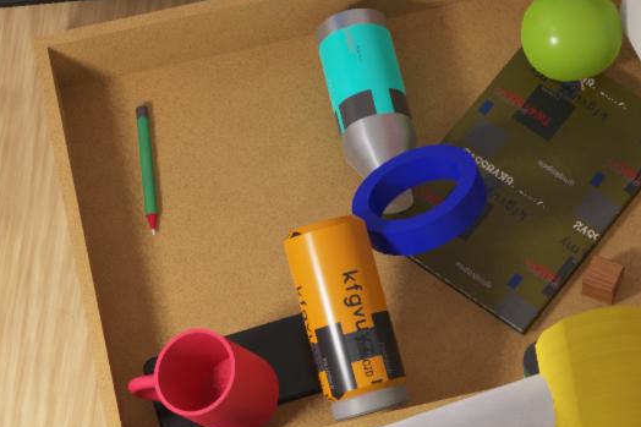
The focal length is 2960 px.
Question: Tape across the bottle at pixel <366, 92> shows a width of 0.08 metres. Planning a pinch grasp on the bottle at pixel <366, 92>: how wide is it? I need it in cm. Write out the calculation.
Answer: Actual size ≈ 8.0 cm (from the question)
Answer: 8.0 cm
